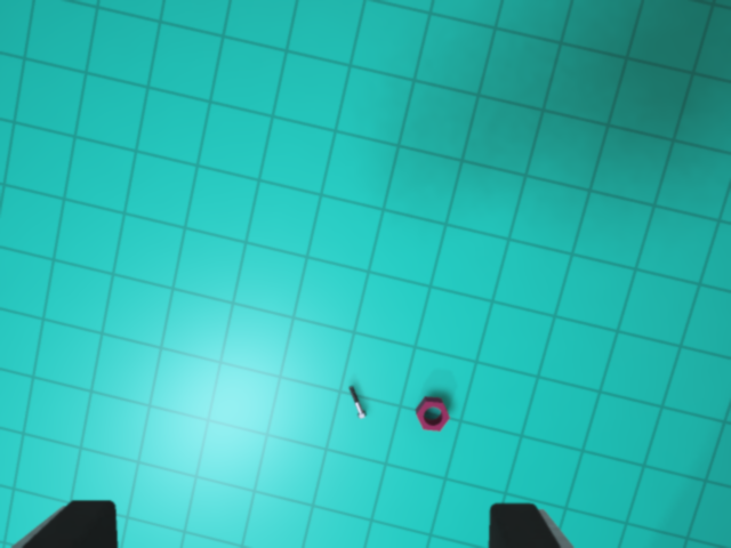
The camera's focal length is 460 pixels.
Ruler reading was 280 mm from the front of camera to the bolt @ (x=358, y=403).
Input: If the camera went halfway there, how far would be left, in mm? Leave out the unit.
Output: 140
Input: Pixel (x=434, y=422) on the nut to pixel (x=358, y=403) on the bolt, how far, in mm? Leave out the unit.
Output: 47
